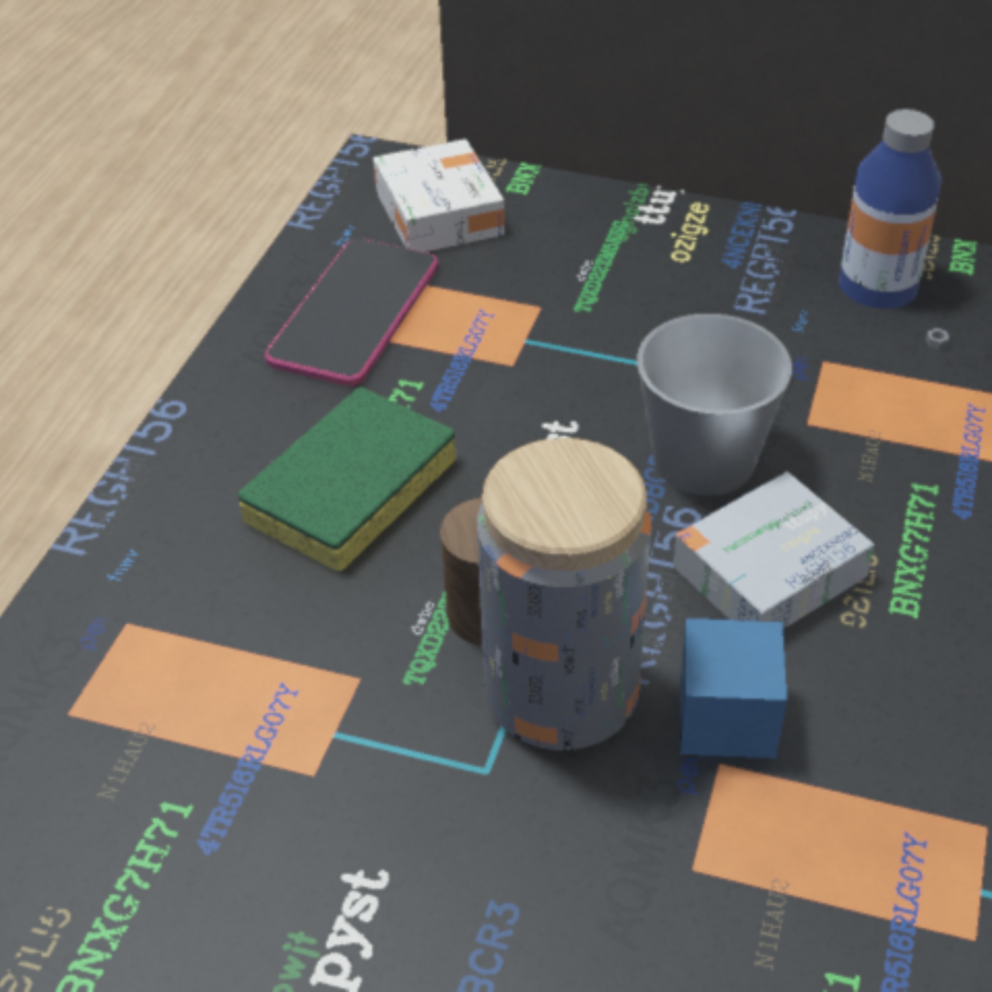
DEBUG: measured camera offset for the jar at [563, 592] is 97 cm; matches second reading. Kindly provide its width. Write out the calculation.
Distance ~ 97.0 cm (your figure)
Edge pixels: (480, 594), (645, 594)
Size in the image = 645 - 480 = 165 px
Focal length ~ 1500 px
Actual size = distance * size in the image / focal length = 97.0 * 165 / 1500 = 10.7 cm
